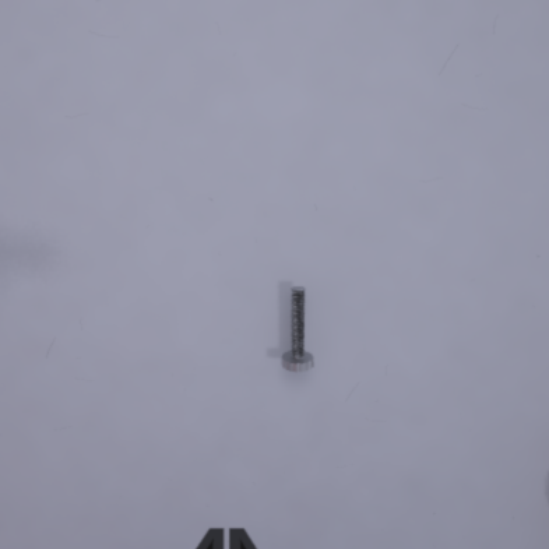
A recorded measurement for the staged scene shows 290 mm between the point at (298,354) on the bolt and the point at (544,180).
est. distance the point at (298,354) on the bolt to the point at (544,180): 290 mm
